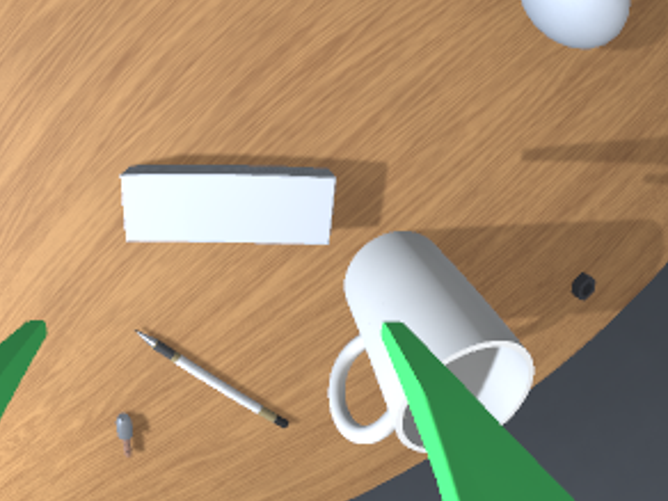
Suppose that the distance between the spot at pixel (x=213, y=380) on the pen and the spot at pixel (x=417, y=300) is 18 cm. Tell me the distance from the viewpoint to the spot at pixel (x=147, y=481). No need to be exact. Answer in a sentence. That's 36 cm.
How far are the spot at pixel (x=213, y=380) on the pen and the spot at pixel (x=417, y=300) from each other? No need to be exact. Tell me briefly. Straight line: 18 cm.
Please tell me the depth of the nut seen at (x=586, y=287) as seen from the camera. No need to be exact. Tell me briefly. Depth: 34 cm.
